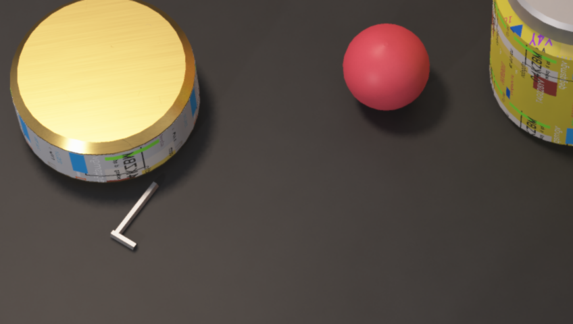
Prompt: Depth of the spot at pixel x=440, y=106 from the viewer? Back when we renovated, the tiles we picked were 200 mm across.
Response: 1128 mm.

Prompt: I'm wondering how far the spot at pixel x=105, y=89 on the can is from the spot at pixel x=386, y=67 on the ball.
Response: 127 mm.

